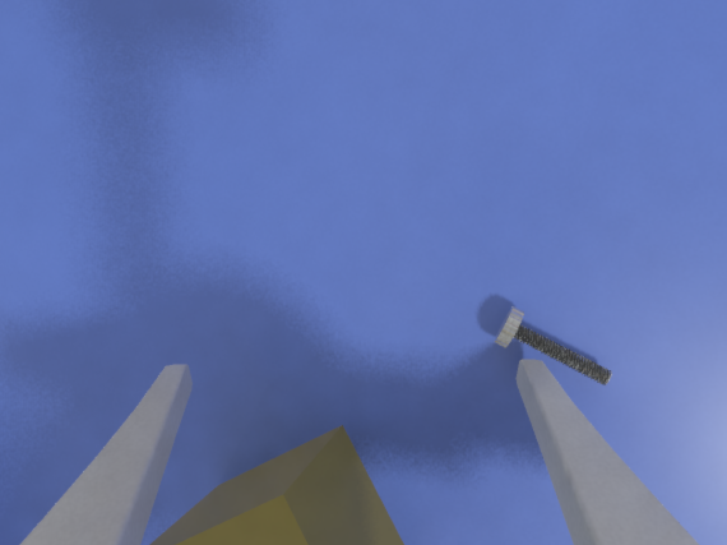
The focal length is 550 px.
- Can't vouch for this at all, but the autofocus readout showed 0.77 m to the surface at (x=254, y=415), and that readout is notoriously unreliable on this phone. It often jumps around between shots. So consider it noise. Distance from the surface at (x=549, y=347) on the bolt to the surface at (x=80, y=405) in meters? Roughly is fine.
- 0.13 m
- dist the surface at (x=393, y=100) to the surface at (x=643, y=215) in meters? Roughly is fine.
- 0.07 m
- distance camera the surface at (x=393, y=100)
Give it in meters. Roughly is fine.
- 0.14 m
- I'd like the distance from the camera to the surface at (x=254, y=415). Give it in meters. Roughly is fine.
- 0.15 m
